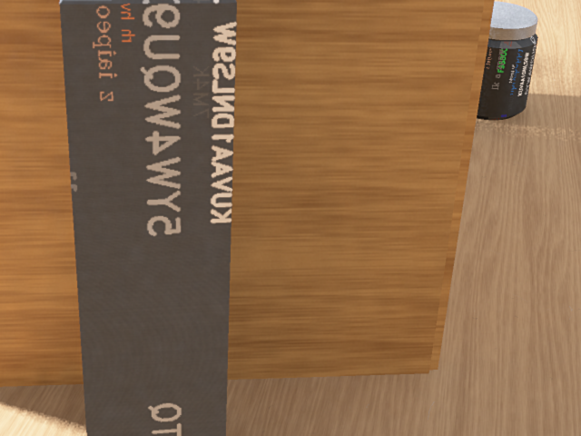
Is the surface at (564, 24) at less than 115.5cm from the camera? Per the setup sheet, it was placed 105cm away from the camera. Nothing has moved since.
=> Yes
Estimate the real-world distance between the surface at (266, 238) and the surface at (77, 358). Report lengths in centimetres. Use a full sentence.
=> The segment joining the surface at (266, 238) and the surface at (77, 358) has a length of 11.6cm.
